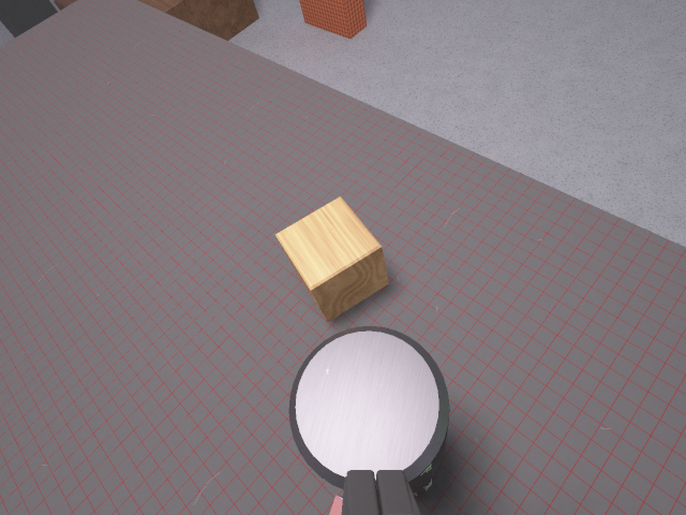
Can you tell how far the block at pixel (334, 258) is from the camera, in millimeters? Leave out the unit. 285
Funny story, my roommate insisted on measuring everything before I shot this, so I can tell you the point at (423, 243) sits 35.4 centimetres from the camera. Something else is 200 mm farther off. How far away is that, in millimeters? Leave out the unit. 554
